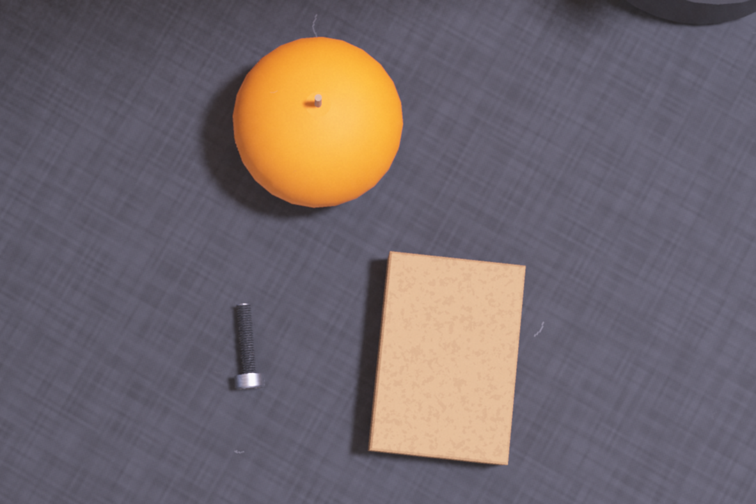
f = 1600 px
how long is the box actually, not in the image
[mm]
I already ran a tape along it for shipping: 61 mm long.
61 mm
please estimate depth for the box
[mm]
486 mm
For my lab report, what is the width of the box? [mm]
42 mm
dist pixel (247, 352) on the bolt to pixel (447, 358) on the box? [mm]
62 mm
